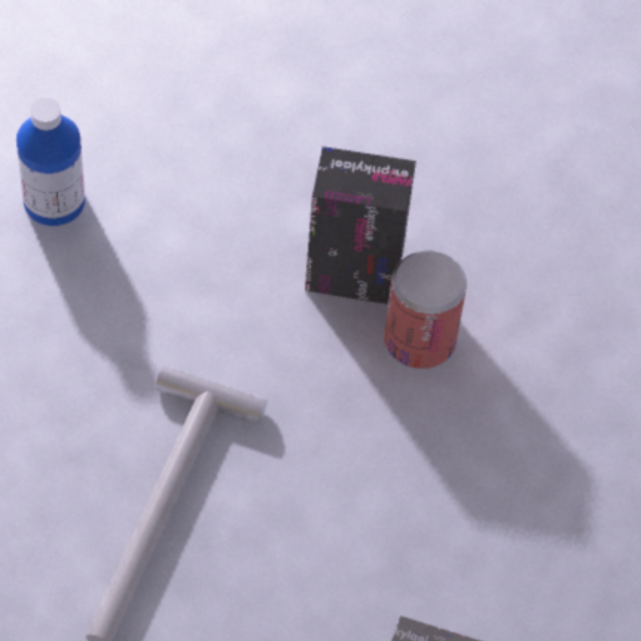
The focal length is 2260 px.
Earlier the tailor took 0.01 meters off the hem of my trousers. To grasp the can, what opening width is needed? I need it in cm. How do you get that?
Depth ≈ 221.5 cm
Edge pixels: (388, 304), (461, 314)
Apparent span = √((461 - 388)² + (314 - 304)²) = 74 px
Physical span = depth · apparent span / focal length = 221.5 · 74 / 2260 = 7.3 cm
